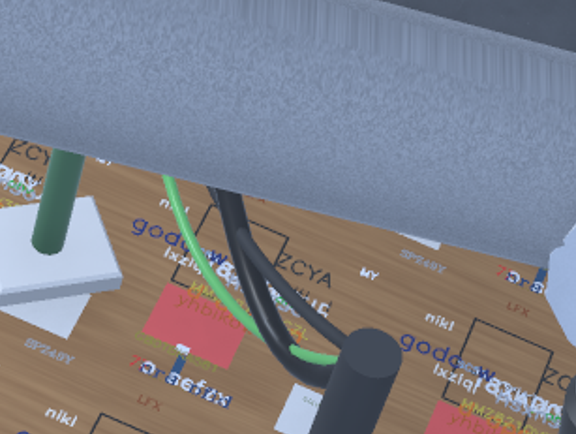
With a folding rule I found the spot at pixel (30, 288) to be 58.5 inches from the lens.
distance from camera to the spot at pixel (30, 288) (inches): 58.5
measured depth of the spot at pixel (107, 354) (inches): 58.5
